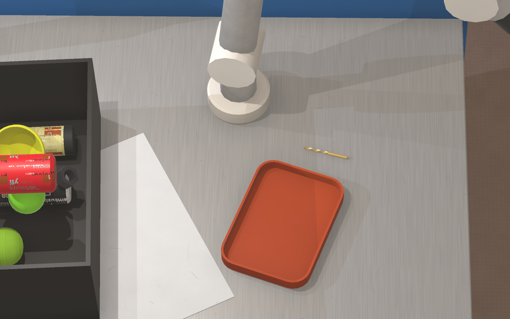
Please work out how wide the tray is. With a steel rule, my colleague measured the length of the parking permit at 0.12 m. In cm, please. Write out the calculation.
Distance from the camera ~ 347.5 cm
Edges: (240, 205), (325, 242)
Apparent size = sqrt((325 - 240)**2 + (242 - 205)**2) = 93 px
Focal length ~ 2100 px
Real size = distance from the camera * apparent size / focal length = 347.5 * 93 / 2100 = 15.4 cm
